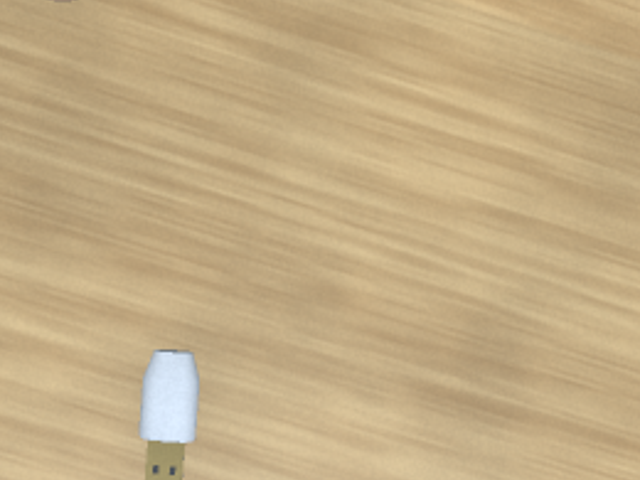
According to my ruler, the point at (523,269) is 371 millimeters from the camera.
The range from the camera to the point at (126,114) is 364 millimeters.
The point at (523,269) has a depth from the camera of 371 millimeters.
